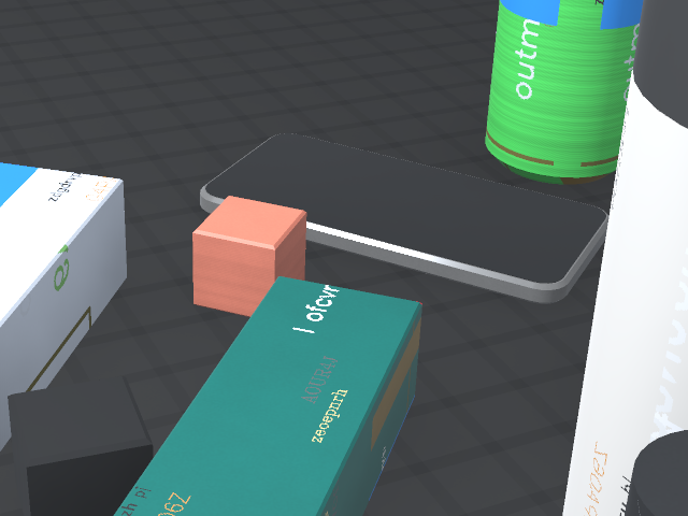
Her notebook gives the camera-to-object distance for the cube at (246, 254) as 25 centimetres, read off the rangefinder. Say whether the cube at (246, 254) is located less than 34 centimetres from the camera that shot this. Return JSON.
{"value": true}
